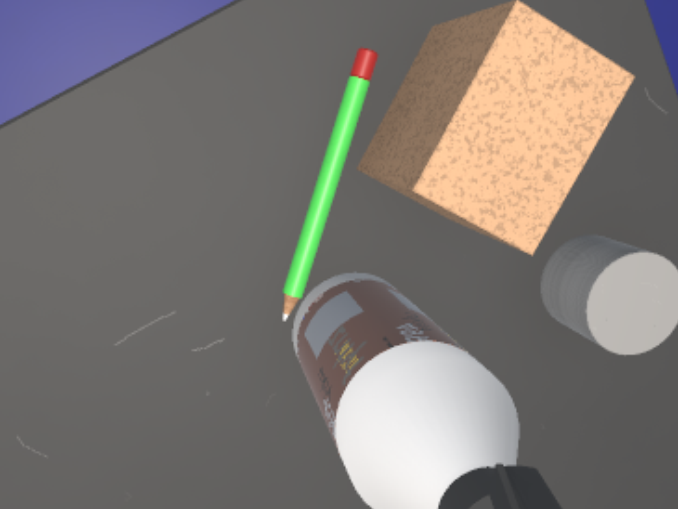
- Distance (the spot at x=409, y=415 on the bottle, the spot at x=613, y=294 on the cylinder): 0.169 m.
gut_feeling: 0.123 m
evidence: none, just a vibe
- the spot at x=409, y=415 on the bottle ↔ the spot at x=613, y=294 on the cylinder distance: 0.169 m.
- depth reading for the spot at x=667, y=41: 1.032 m.
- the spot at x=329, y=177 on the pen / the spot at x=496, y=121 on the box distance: 0.1 m.
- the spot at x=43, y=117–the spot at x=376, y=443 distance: 0.218 m.
